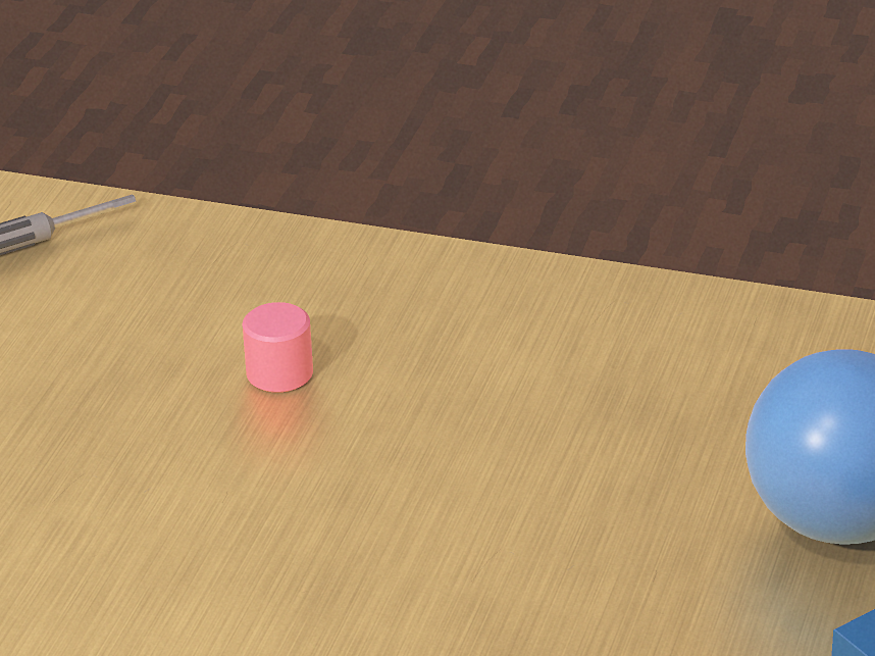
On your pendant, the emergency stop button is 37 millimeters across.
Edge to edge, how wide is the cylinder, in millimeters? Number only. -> 25
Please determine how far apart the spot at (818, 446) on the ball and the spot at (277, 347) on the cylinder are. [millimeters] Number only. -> 217
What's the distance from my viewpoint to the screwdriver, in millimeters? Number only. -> 1164
